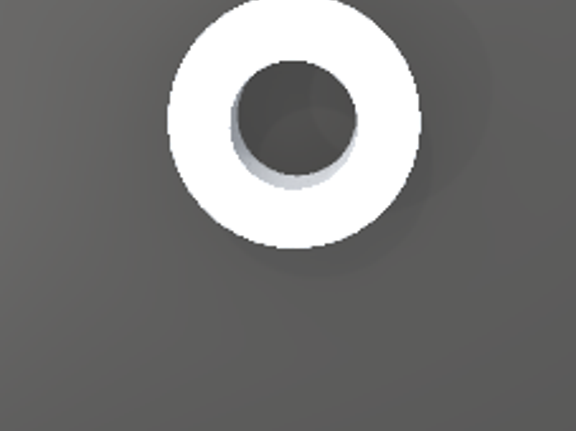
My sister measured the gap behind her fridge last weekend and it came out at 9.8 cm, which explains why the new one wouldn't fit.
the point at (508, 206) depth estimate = 24.6 cm
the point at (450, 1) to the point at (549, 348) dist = 10 cm
